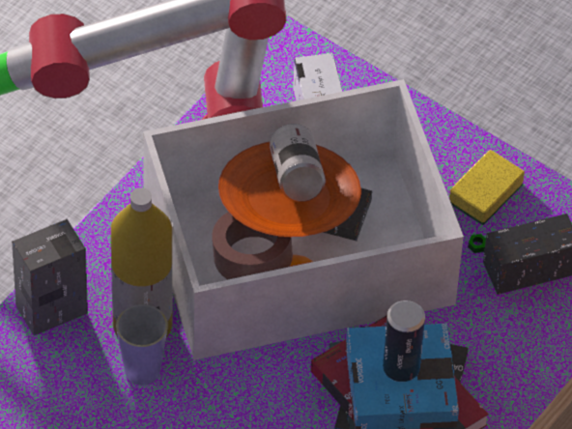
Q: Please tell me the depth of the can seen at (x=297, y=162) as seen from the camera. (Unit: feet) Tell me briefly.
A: Its depth is about 16.5 ft.
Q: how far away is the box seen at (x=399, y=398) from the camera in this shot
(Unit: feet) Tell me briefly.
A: 16.1 ft.
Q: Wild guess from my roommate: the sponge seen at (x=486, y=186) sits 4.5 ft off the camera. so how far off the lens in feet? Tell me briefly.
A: Somewhere near 17.1 ft.
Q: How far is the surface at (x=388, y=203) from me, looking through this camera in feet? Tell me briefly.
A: That's 17.2 ft.
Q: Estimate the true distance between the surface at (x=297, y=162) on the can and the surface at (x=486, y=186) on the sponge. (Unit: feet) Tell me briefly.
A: About 1.2 ft.
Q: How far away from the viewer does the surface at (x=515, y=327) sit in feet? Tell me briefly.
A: I'd say 16.8 ft.
